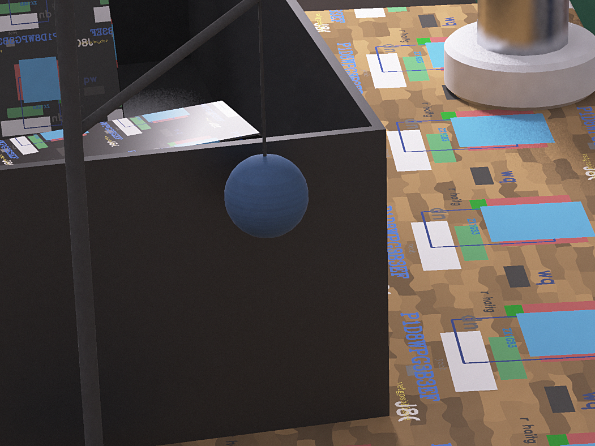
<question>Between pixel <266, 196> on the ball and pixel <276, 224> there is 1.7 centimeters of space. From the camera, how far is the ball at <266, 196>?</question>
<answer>122.3 centimeters</answer>
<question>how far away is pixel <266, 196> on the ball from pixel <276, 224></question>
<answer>1.7 centimeters</answer>
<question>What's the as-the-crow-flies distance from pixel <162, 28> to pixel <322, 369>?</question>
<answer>60.7 centimeters</answer>
